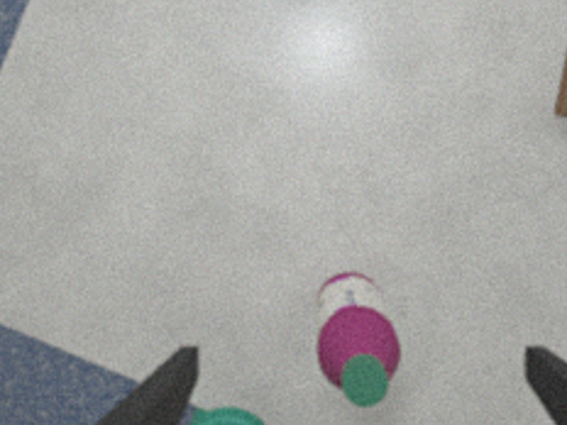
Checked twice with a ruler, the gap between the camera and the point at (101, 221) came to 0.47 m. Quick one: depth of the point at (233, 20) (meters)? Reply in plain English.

The distance between the lens and the point at (233, 20) is 0.431 m.

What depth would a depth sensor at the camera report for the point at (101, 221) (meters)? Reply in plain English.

The camera is separated from the point at (101, 221) by 0.47 m.

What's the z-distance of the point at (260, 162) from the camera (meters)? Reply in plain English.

The distance between the lens and the point at (260, 162) is 0.45 m.

